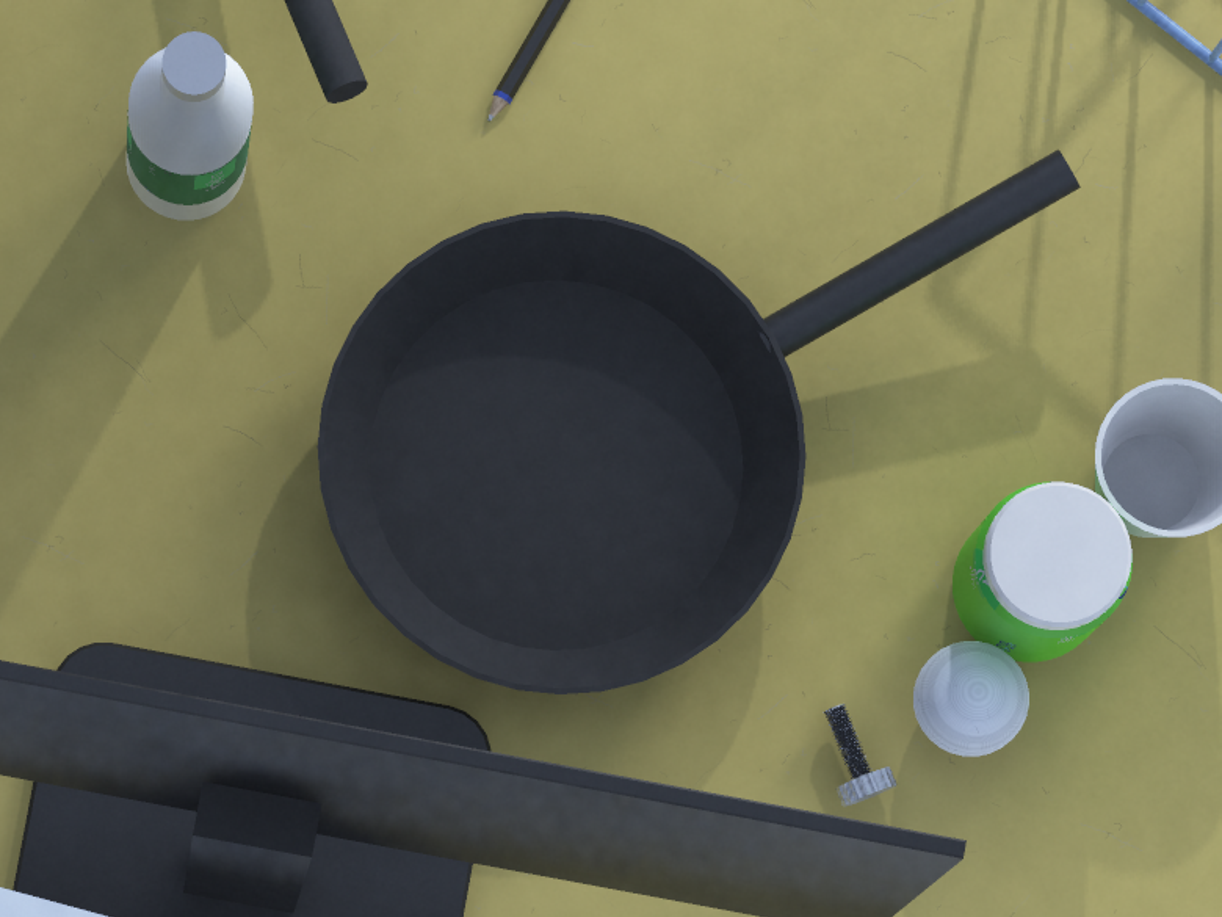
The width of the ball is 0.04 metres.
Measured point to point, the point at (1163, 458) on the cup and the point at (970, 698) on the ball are 0.12 metres apart.
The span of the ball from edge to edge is 0.04 metres.
